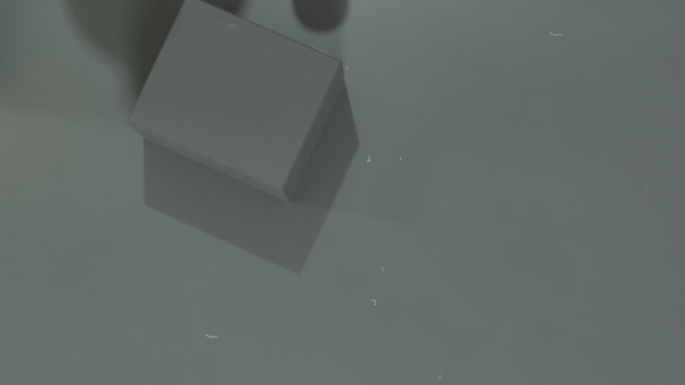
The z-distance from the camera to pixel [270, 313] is 83.3 cm.
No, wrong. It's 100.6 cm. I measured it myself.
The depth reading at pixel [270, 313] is 100.6 cm.
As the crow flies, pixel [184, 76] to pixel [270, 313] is 18.3 cm.
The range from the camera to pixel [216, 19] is 96.7 cm.
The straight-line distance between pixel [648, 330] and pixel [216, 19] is 37.7 cm.
